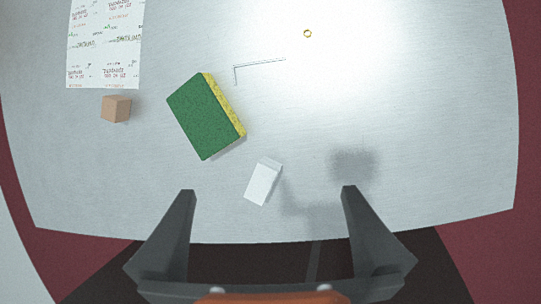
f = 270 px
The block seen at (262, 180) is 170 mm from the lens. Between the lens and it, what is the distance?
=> According to the information above, 170 mm.
